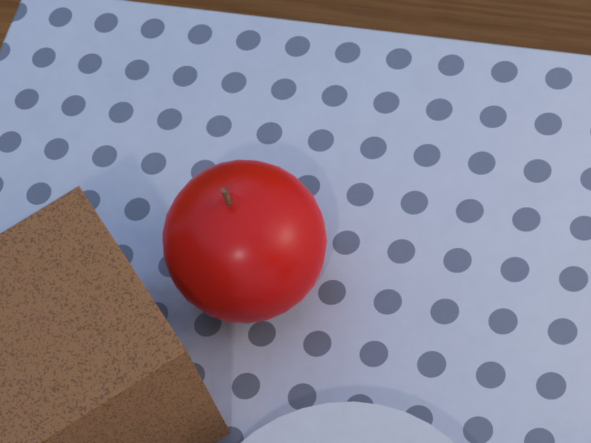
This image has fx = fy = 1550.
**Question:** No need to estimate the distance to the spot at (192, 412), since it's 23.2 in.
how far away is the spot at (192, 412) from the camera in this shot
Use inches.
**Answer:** 23.2 in.

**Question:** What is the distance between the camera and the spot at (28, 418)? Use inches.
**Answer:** 21.6 in.

